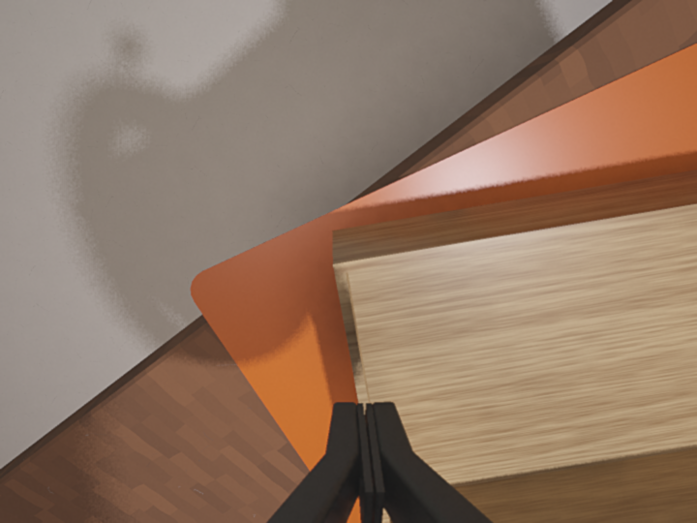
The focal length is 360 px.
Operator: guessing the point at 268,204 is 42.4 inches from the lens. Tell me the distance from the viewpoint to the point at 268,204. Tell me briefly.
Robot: The camera sees the point at 268,204 at a depth of 43.2 inches.
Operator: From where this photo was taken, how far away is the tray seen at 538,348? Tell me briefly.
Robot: In camera coordinates, the tray seen at 538,348 has a depth of 7.2 inches.
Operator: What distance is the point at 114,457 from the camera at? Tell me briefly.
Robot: The z-distance from the camera to the point at 114,457 is 7.8 inches.
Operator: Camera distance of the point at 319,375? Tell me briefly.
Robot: Measured from the camera, the point at 319,375 is 7.3 inches away.
